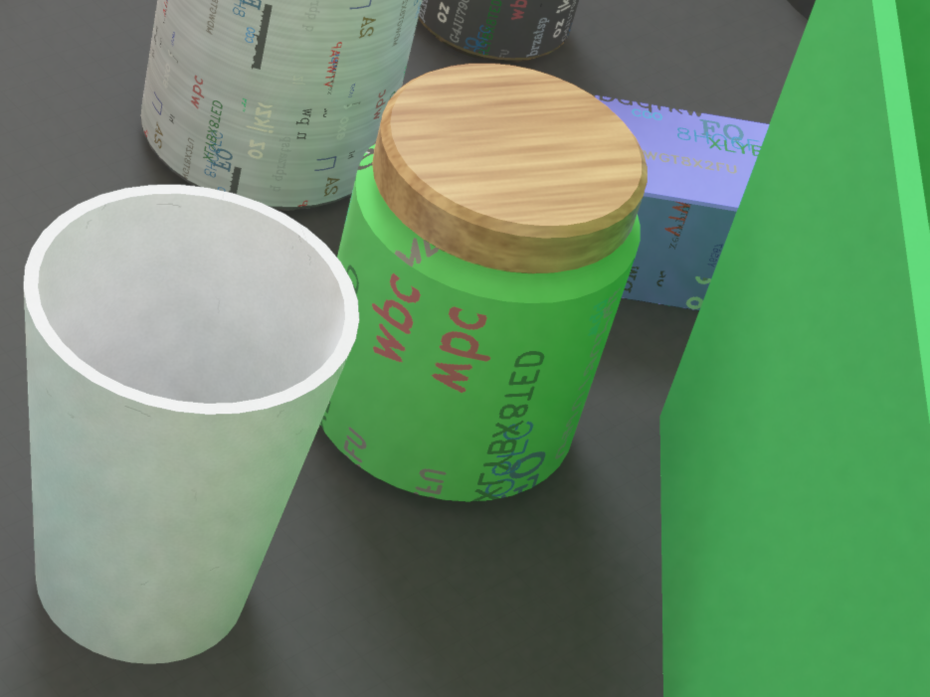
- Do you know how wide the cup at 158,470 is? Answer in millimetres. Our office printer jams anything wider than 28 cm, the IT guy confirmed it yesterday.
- 65mm
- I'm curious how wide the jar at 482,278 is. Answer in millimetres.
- 69mm
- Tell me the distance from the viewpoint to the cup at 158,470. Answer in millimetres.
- 501mm
